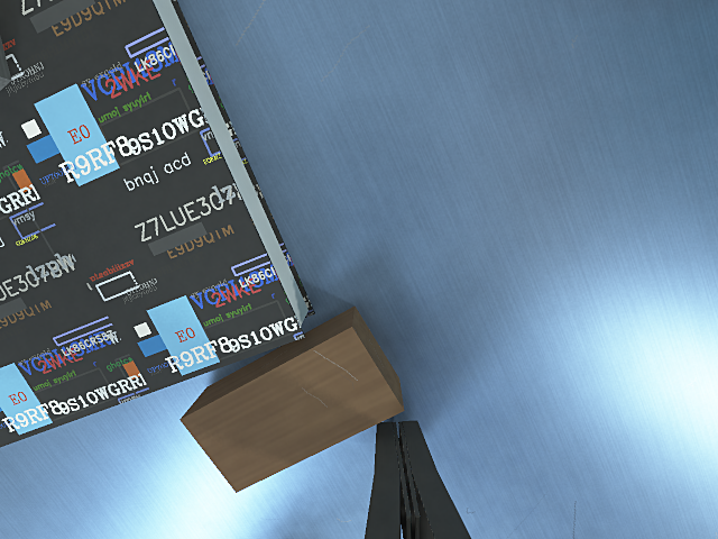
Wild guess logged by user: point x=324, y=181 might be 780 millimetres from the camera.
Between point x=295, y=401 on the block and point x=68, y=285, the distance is 73 millimetres.
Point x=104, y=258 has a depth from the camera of 99 millimetres.
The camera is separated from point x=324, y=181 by 112 millimetres.
